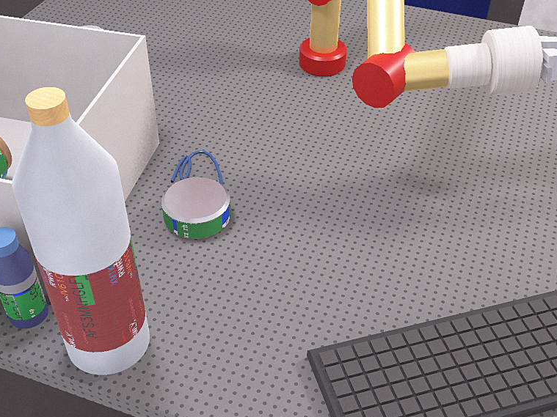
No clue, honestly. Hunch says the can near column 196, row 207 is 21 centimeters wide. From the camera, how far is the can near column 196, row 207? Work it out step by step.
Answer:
Physical span ≈ 8.2 cm
Edges: (162, 208), (230, 208)
Span in the image = 230 - 162 = 68 px
Focal length ≈ 700 px
Distance from the camera = focal length × physical span / span in the image = 700 × 8.2 / 68 = 84.4 cm
